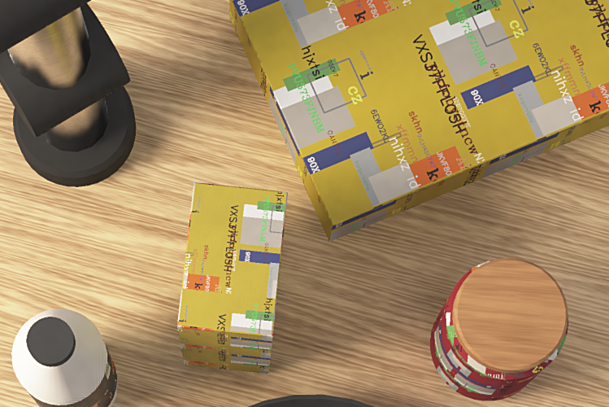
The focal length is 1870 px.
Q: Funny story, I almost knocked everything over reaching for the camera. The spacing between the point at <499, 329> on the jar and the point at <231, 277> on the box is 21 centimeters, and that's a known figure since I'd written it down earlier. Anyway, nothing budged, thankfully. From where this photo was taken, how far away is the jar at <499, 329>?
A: 142.6 centimeters
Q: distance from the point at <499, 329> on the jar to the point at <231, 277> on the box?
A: 21 centimeters
